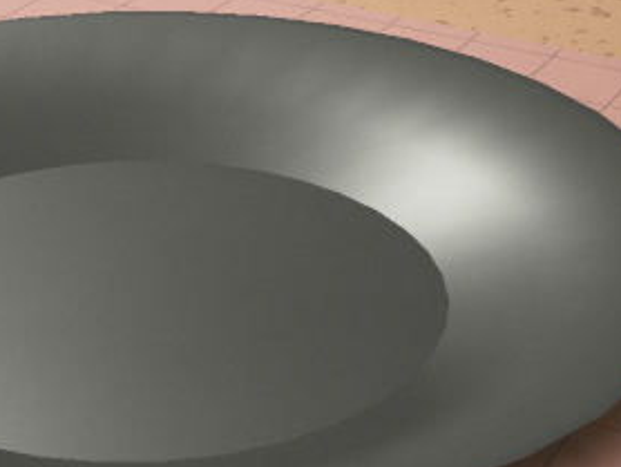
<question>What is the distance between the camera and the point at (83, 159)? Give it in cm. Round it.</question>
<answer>39</answer>
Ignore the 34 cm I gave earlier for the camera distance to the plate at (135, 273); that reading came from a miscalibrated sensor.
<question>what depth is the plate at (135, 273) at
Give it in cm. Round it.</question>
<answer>35</answer>
